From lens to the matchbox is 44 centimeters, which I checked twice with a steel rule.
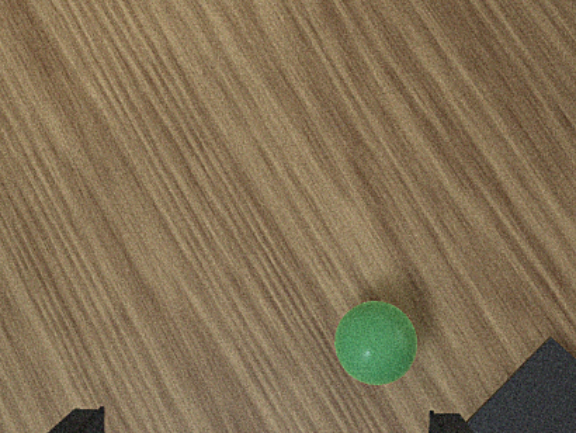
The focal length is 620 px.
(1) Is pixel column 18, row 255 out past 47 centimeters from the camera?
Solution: nope
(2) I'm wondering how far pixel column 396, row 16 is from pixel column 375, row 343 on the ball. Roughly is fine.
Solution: That's roughly 18 centimeters.
